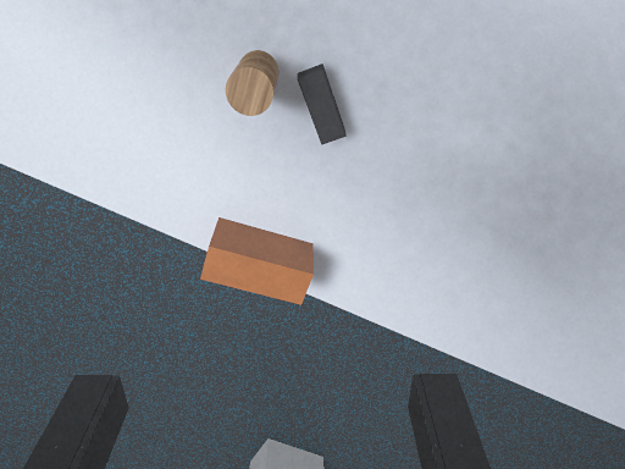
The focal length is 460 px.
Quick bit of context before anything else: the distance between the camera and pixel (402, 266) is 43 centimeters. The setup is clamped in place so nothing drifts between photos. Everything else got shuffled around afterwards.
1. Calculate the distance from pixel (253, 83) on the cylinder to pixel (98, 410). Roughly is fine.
About 23 centimeters
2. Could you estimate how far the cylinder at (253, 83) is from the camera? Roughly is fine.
About 28 centimeters
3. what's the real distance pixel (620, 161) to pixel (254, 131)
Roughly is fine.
About 30 centimeters
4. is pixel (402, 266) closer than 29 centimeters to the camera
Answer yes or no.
No
